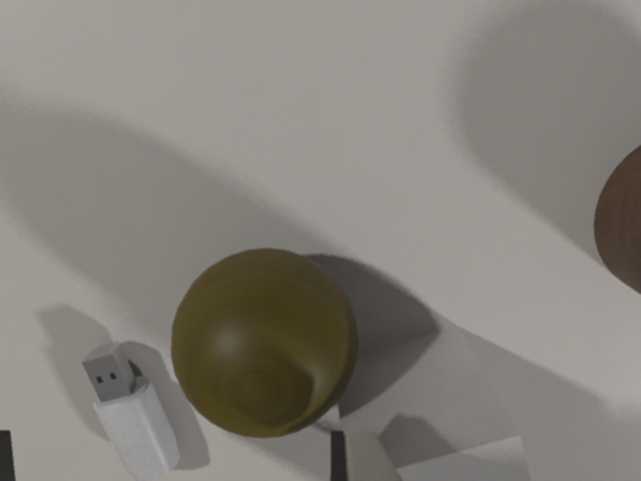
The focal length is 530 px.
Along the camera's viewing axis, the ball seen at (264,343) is 9.5 centimetres out.
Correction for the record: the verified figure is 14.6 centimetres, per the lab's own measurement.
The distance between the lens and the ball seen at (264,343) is 14.6 centimetres.
